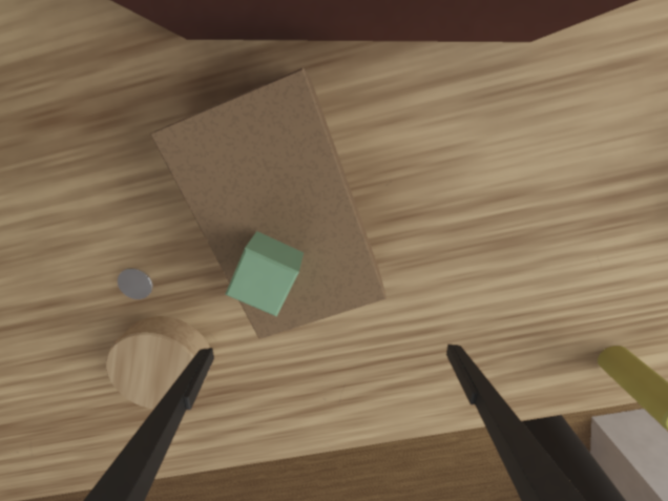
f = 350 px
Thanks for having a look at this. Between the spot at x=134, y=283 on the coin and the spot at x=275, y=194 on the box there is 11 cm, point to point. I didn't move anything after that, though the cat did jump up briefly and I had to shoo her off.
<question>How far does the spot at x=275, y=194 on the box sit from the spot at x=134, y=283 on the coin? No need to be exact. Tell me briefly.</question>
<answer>The stated value is 11 cm.</answer>
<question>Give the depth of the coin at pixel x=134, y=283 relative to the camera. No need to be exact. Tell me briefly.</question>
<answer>It's 19 cm away.</answer>
